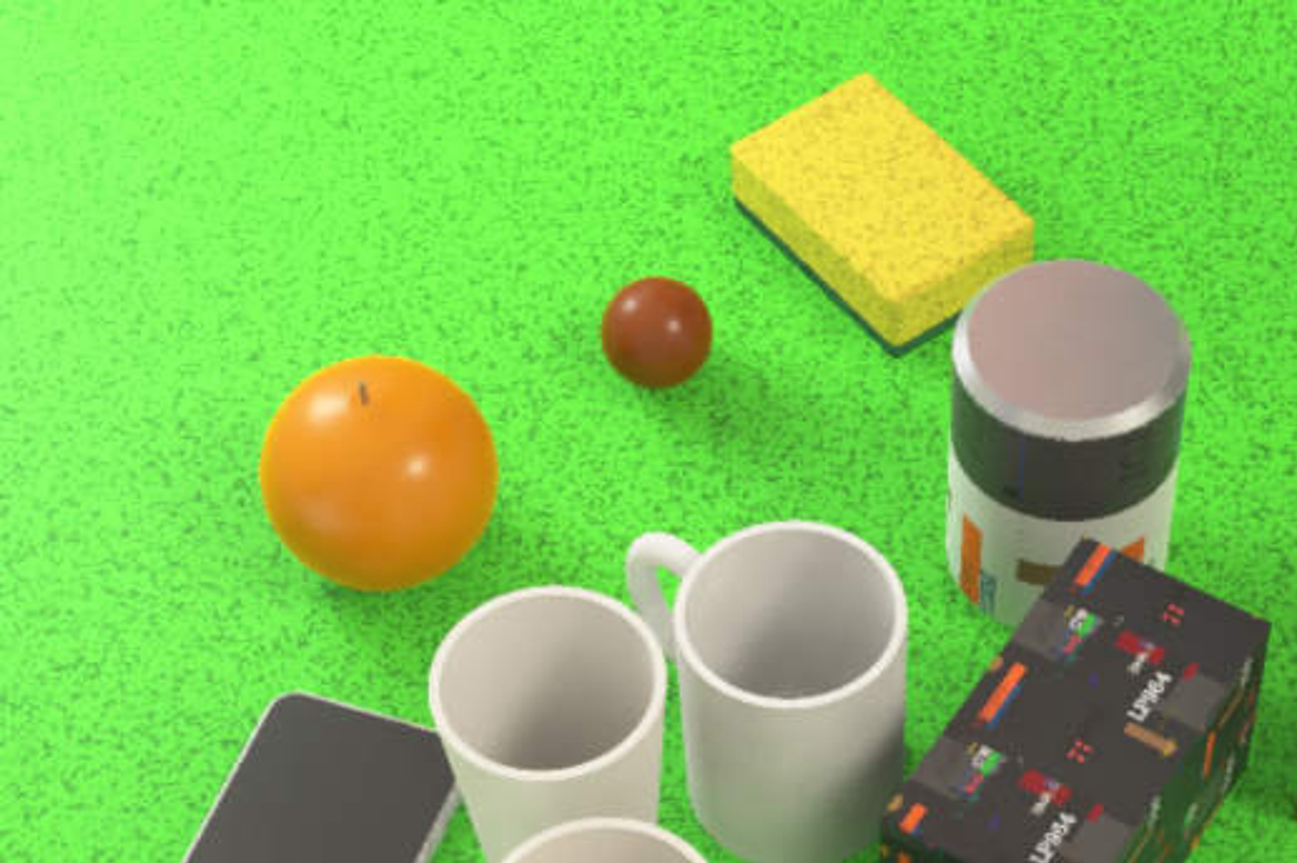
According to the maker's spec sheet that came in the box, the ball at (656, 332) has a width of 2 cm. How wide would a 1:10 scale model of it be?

0.2 cm

